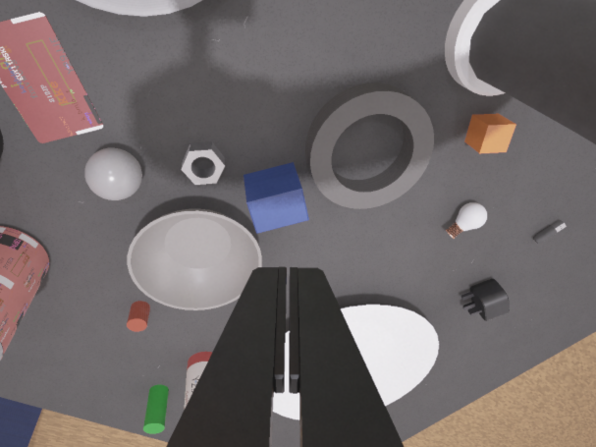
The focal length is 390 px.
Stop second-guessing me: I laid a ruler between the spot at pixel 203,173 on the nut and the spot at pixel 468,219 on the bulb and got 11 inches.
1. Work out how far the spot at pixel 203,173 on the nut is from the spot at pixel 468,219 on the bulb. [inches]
The stated value is 11 inches.
